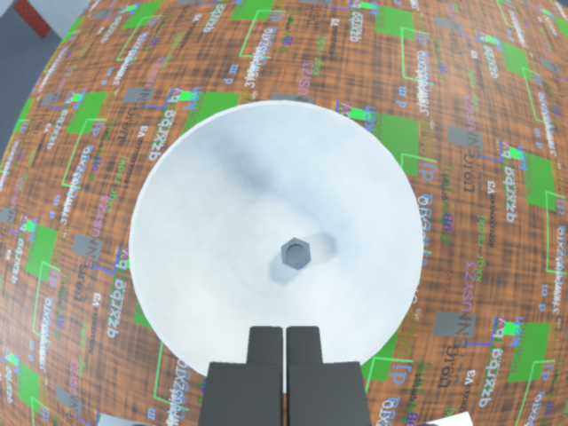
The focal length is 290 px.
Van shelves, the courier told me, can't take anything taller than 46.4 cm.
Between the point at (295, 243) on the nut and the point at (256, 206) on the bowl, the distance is 4.2 cm.
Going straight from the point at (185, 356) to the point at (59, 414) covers 20.9 cm.
